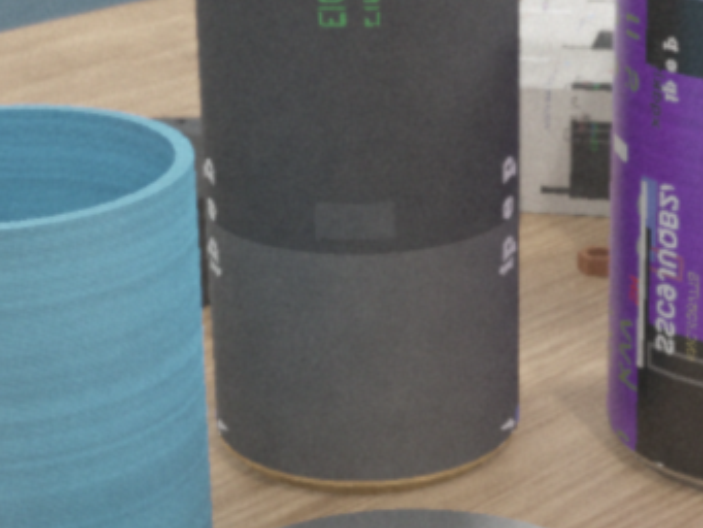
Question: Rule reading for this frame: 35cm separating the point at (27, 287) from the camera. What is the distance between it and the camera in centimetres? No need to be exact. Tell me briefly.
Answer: I'll go with the given 35cm.

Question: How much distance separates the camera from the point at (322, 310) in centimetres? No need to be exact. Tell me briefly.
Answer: That's 42cm.

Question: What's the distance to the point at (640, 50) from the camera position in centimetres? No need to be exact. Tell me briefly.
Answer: It's 42cm away.

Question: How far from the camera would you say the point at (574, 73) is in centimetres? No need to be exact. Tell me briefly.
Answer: 60cm.

